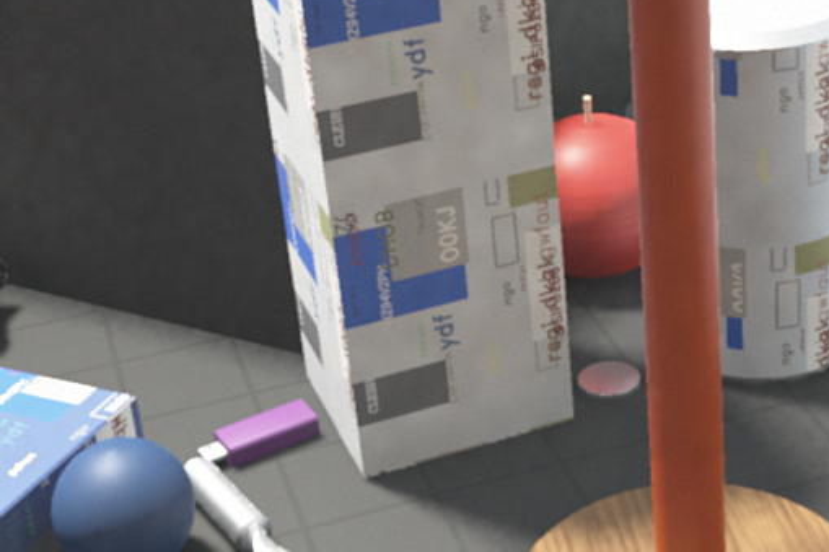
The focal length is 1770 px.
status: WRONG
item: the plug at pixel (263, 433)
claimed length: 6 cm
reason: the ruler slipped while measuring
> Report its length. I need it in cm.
3.7
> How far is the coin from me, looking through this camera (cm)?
57.6
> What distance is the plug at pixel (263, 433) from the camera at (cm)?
55.2
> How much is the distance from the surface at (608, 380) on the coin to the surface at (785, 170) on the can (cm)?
9.6
